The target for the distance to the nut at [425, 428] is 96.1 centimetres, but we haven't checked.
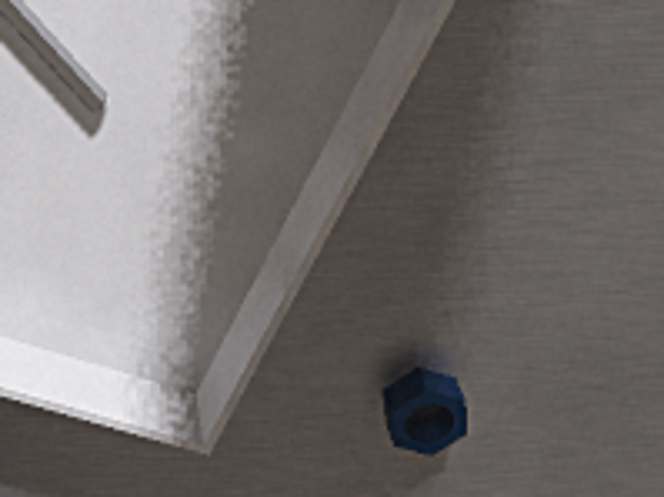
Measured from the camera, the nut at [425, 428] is 48.7 centimetres away.
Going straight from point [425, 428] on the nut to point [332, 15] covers 16 centimetres.
